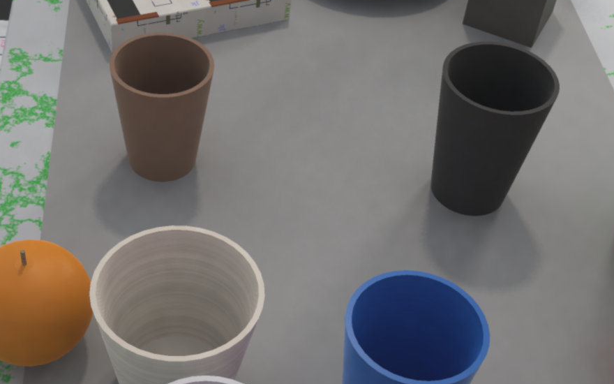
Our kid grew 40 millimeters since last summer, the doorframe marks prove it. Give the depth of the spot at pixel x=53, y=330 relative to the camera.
Close to 531 millimeters.
